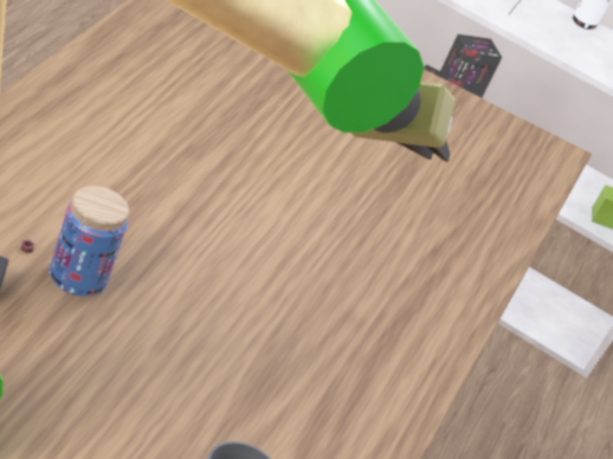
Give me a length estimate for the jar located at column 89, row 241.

around 0.5 feet

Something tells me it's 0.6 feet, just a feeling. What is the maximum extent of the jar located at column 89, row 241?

around 0.5 feet

